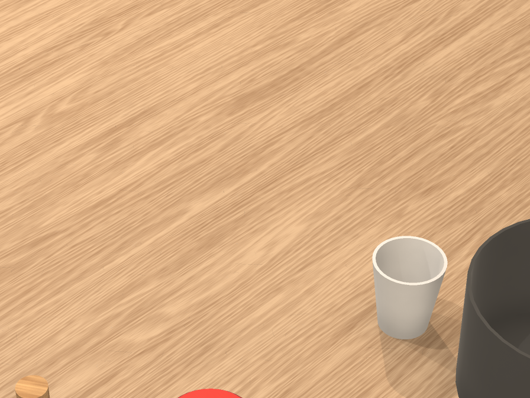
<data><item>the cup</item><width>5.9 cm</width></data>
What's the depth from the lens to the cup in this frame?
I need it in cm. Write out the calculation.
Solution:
Physical size ≈ 5.9 cm (given)
Opposite edges: (374, 276), (436, 297)
Apparent size = √((436 − 374)² + (297 − 276)²) = 65 px
Focal length ≈ 1330 px
Depth = focal length × physical size ÷ apparent size = 1330 × 5.9 ÷ 65 = 120.7 cm
